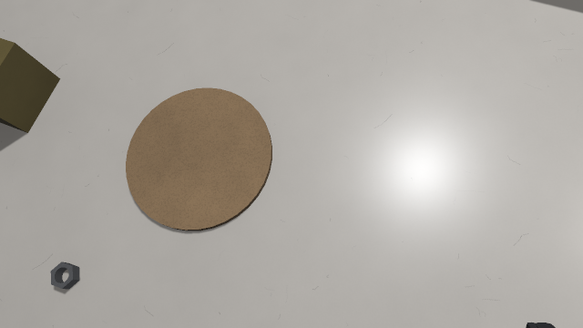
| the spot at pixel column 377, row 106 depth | 25 cm |
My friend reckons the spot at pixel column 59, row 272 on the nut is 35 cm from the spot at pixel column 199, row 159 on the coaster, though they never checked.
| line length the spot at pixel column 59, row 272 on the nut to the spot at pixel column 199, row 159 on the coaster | 10 cm |
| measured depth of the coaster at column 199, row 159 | 25 cm |
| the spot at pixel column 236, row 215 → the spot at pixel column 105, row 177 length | 9 cm |
